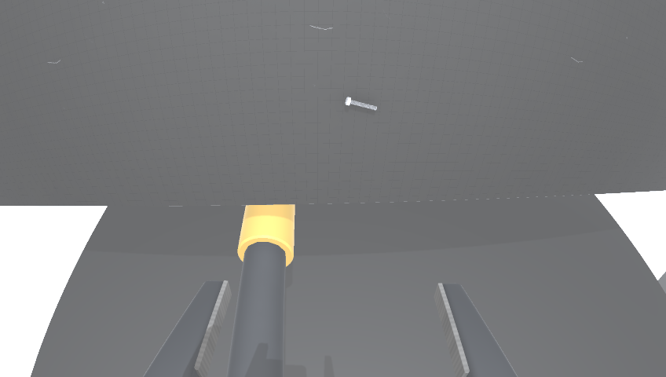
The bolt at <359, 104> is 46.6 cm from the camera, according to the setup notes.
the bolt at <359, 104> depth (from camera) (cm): 46.6
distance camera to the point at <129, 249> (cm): 102.8
